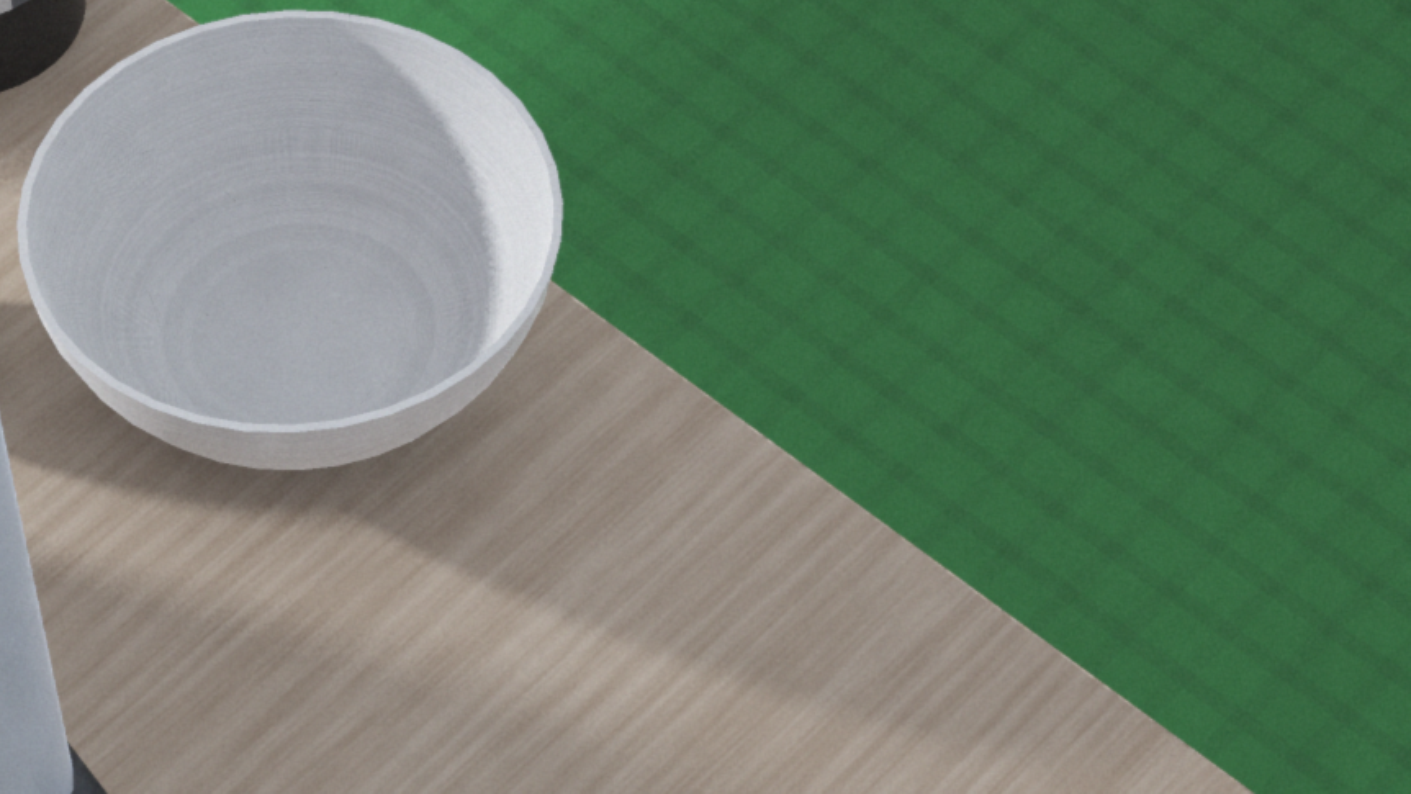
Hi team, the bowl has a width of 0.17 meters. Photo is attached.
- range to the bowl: 1.46 meters.
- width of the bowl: 0.17 meters.
